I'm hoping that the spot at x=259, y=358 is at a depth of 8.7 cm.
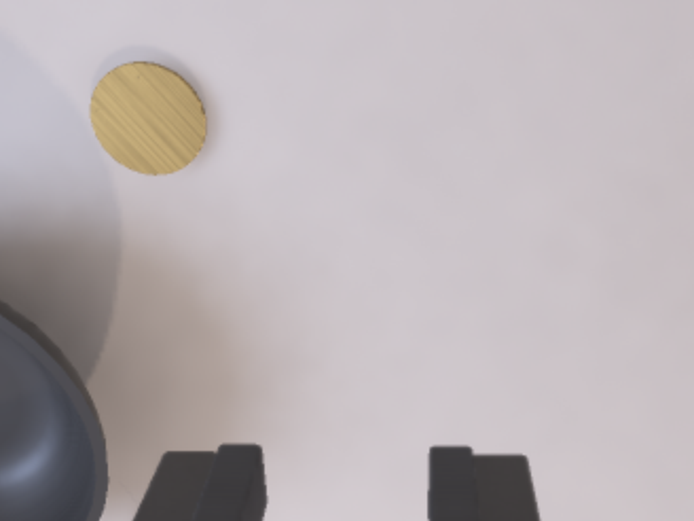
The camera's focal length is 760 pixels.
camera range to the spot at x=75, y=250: 20 cm
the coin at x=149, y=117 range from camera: 18.3 cm
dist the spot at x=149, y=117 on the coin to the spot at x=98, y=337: 6.3 cm
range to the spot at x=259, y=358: 21 cm
